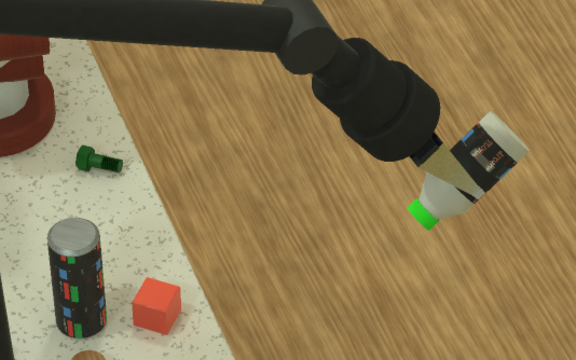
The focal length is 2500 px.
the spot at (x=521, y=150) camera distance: 2.32 m
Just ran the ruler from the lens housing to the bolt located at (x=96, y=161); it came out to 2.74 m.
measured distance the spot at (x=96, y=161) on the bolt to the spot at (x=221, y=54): 1.25 m
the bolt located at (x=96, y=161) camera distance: 2.74 m
